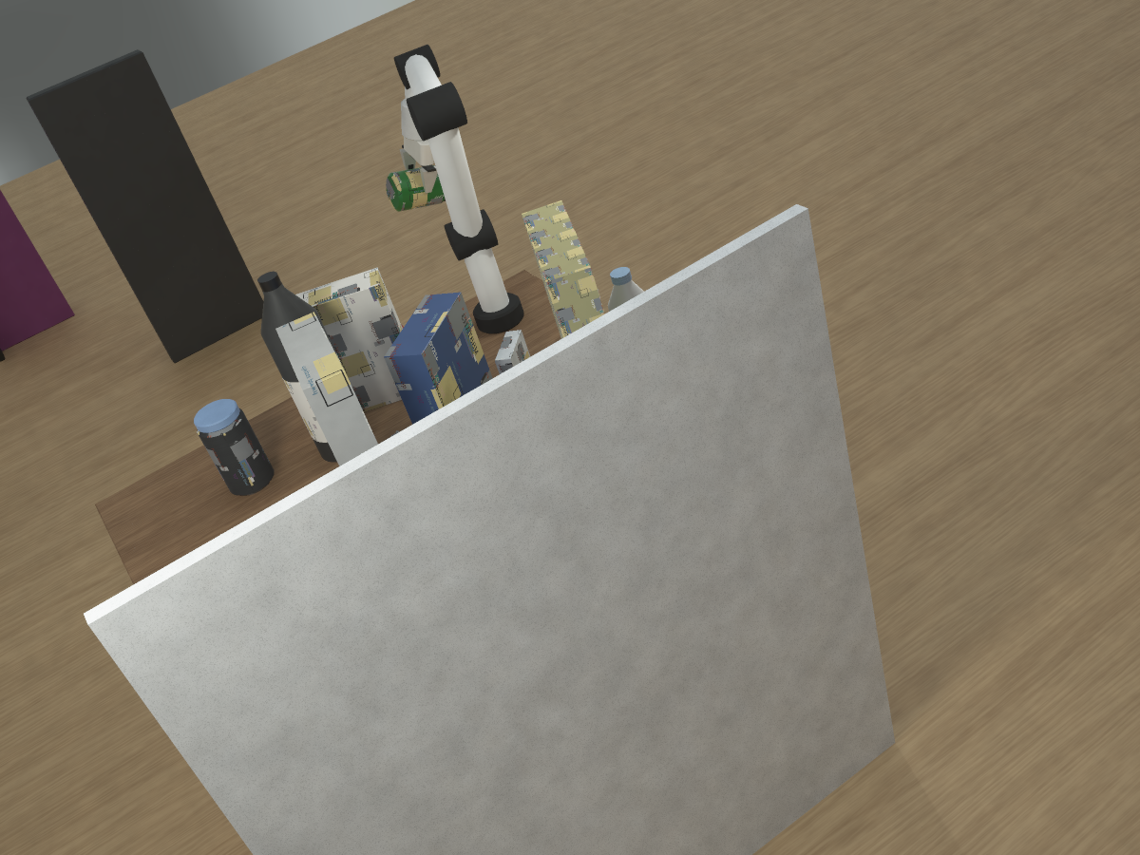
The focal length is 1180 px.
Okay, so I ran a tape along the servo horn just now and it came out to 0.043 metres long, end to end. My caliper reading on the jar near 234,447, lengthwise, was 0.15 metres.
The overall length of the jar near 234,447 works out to 0.15 metres.
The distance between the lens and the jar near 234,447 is 1.75 metres.
